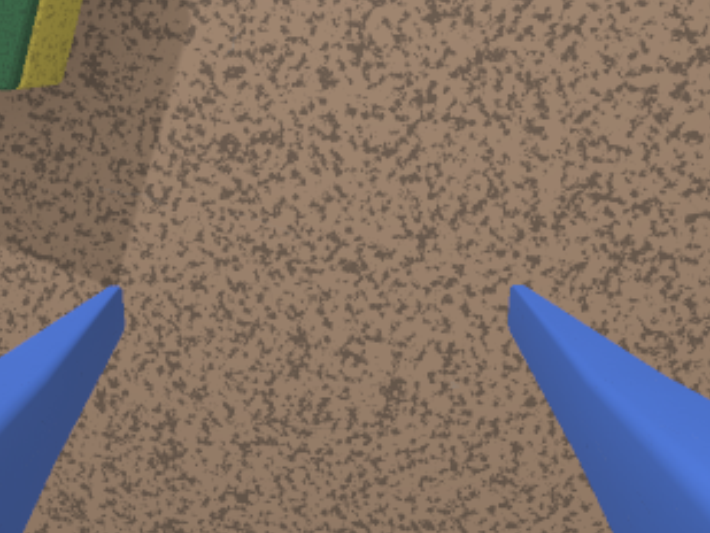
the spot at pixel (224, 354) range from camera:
25.7 centimetres
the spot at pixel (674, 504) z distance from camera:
10 centimetres
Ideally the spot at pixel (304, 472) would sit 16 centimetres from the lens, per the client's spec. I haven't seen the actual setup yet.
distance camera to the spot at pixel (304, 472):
27 centimetres
